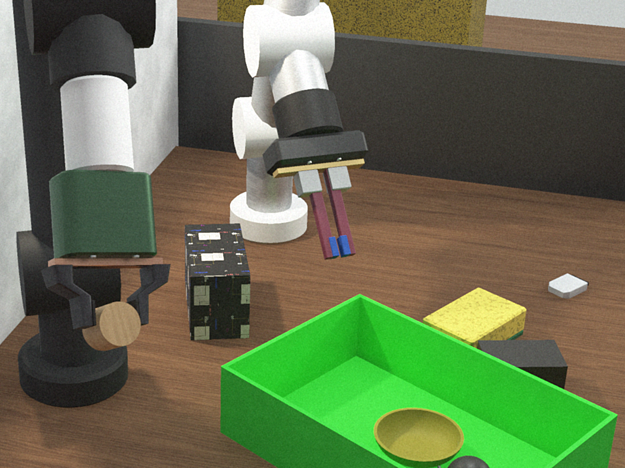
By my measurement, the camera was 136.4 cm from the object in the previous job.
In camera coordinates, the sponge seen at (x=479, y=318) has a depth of 129.4 cm.
